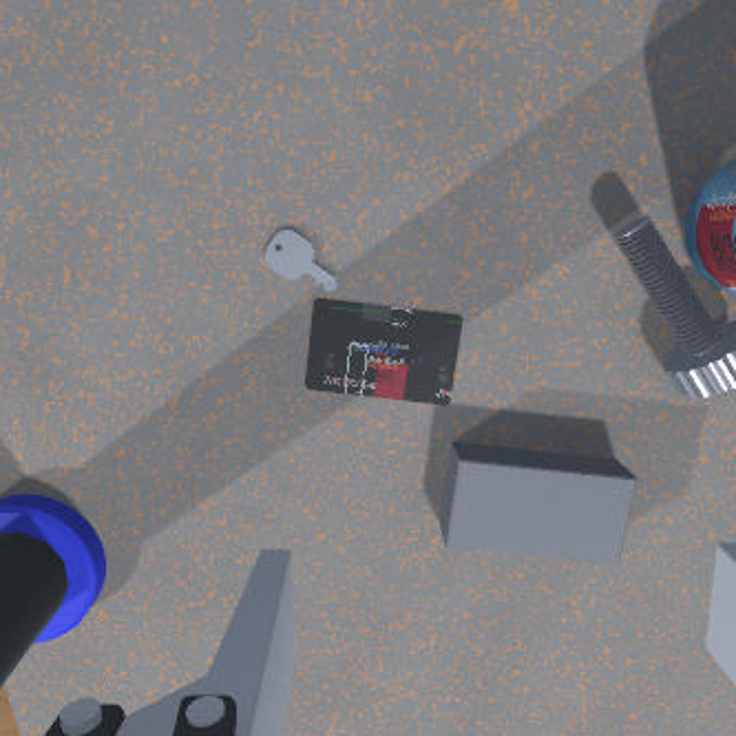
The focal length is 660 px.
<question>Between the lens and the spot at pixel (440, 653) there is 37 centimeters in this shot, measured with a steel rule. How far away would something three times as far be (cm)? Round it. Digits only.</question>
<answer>111</answer>
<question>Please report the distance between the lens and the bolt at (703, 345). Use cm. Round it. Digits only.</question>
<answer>31</answer>
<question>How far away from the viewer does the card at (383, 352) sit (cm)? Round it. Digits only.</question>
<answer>33</answer>
